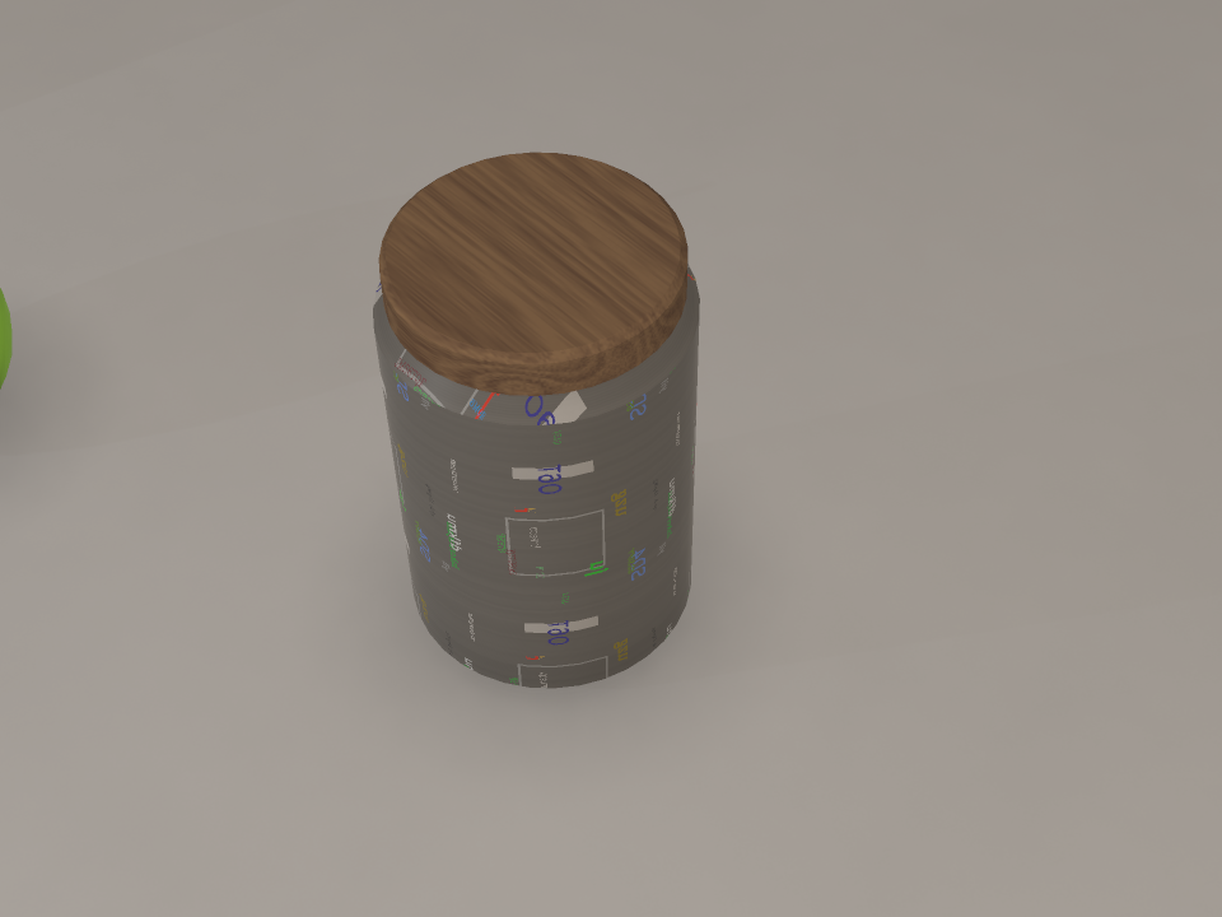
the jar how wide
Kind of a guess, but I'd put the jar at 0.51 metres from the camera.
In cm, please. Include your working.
Distance ≈ 50.3 cm
Edge pixels: (388, 420), (695, 420)
Size in pixels = 695 - 388 = 307 px
Focal length ≈ 1900 px
Physical size = distance × size in pixels / focal length = 50.3 × 307 / 1900 = 8.1 cm
